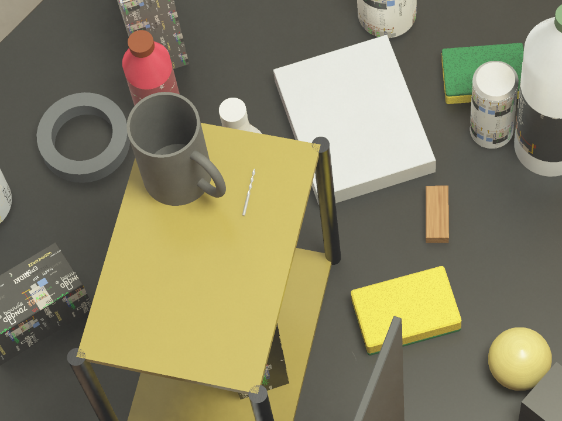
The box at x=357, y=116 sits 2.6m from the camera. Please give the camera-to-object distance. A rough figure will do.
2.6m

